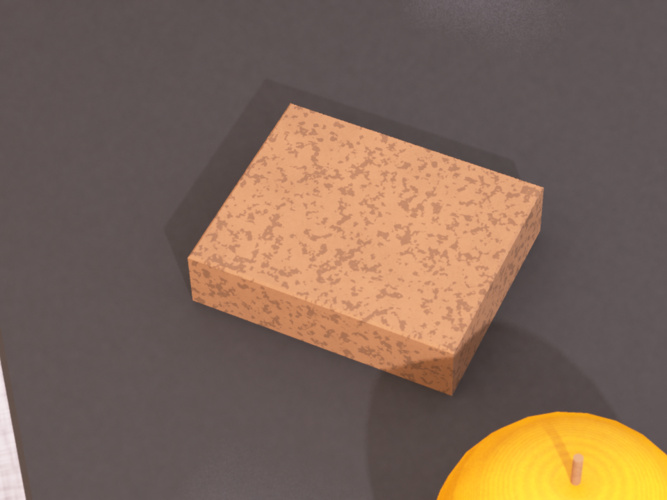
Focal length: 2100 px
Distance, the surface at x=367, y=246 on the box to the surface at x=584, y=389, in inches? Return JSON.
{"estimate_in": 3}
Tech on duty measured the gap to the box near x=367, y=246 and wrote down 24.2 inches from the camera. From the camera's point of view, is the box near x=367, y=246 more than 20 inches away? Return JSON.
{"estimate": true}
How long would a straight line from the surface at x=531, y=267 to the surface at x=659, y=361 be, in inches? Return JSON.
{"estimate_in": 2}
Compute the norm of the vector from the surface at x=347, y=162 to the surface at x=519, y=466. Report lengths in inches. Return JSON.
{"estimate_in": 5.9}
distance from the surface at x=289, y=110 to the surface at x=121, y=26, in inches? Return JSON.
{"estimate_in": 3.4}
